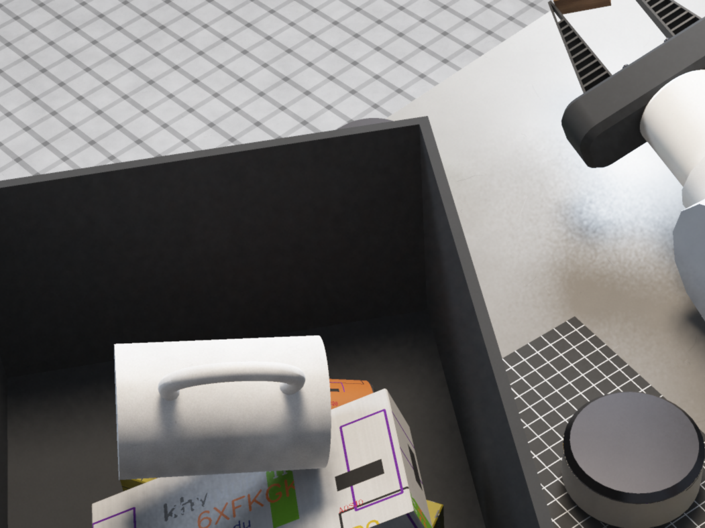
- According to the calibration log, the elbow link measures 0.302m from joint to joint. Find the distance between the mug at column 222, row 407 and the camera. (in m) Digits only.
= 0.808
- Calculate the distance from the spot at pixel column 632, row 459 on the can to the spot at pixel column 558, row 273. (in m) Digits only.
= 0.196
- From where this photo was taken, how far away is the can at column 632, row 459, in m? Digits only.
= 0.918
